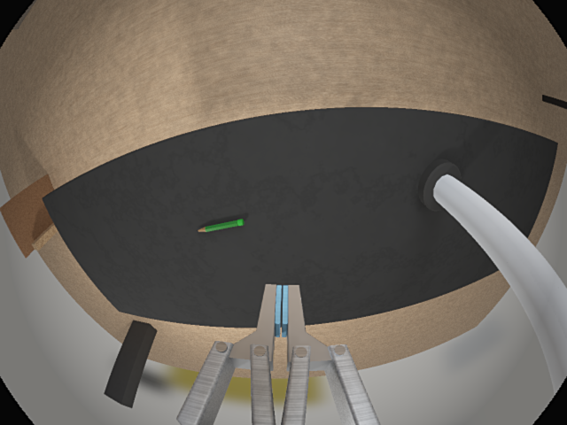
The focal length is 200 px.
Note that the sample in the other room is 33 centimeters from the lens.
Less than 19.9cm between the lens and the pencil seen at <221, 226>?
no

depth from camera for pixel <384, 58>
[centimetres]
72.4cm

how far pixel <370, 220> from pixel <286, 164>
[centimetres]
16.9cm

